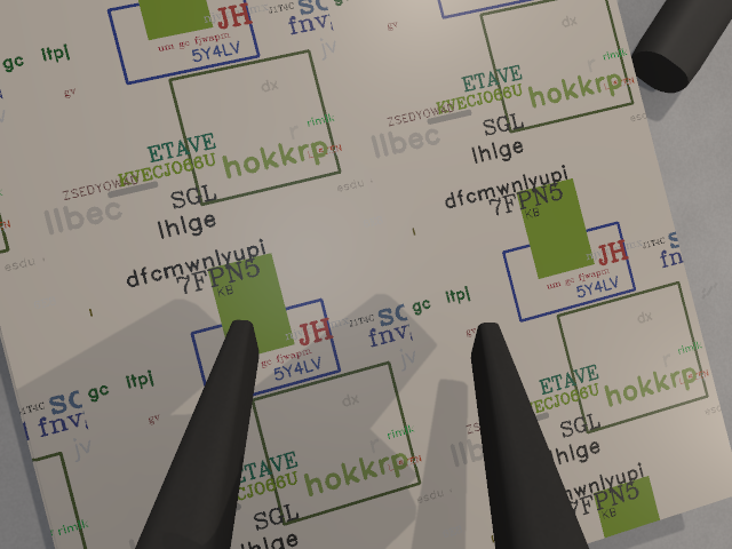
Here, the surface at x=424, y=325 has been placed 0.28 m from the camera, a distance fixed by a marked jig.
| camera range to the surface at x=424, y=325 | 0.28 m |
